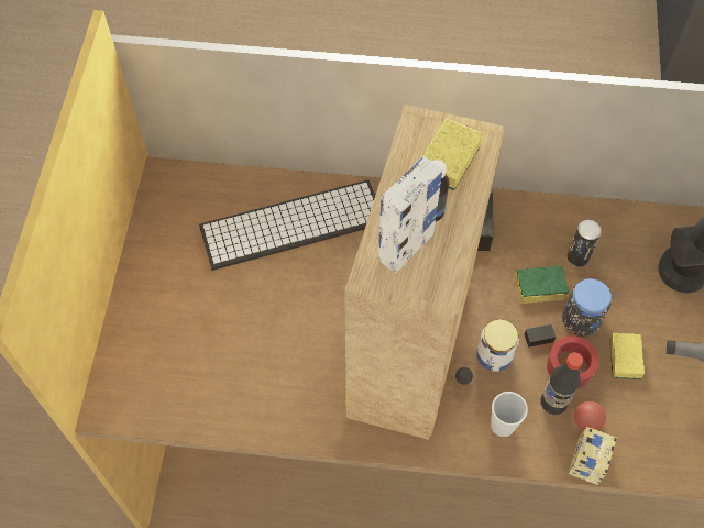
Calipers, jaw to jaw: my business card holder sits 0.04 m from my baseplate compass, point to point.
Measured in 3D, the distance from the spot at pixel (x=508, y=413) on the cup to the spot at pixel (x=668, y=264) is 0.54 m.
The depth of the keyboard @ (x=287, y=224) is 2.32 m.
